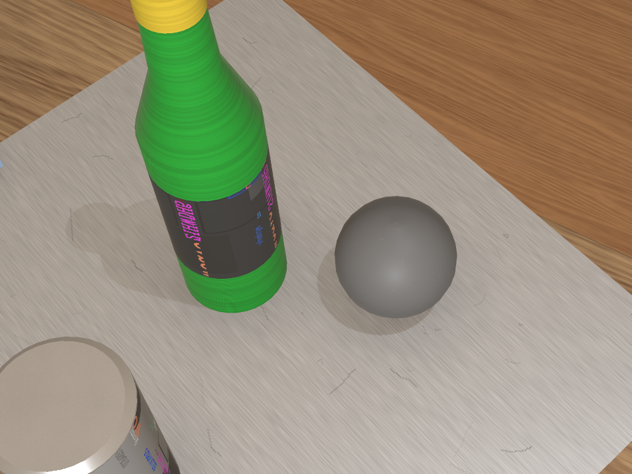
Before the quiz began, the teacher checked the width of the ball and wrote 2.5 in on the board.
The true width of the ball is 2.5 in.
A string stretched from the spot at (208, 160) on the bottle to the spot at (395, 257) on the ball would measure 4.6 in.
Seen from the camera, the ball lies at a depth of 21 in.
